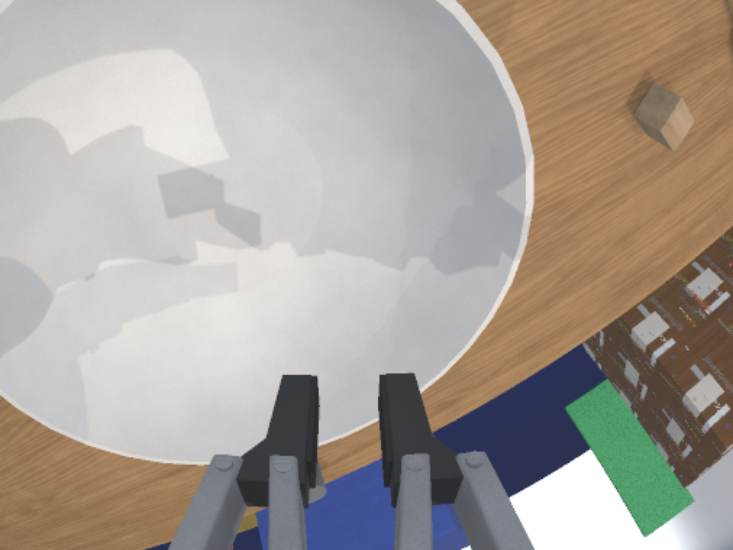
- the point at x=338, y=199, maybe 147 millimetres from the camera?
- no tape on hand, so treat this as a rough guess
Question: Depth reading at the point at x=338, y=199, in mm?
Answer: Around 168 millimetres

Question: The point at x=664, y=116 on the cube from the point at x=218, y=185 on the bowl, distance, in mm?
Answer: Around 213 millimetres

